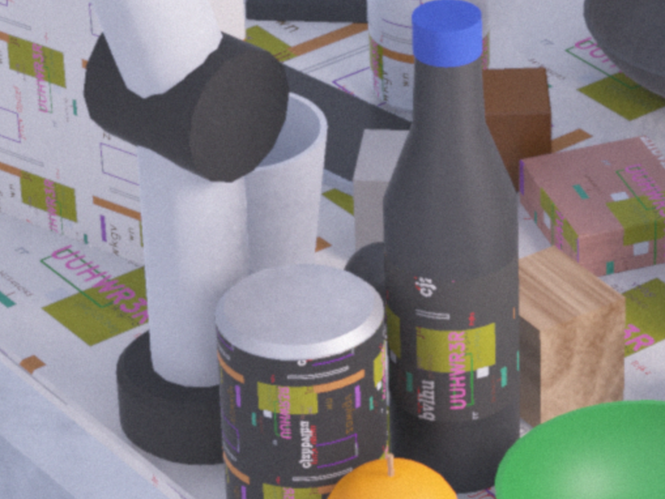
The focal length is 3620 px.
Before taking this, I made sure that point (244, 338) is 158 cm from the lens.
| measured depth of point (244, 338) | 158 cm. |
